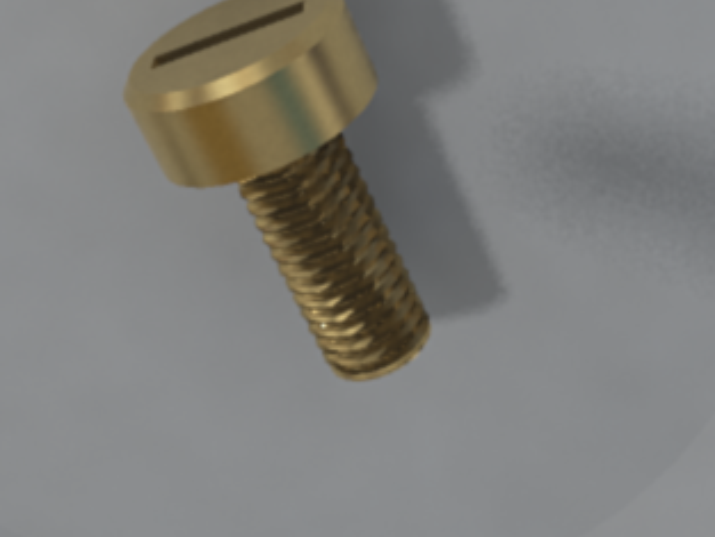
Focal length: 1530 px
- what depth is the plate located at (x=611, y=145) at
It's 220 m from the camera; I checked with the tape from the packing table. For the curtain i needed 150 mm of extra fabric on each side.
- Roughly 216 mm. The 220 m figure must have the wrong number or unit.
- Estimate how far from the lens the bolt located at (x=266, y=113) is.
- About 181 mm.
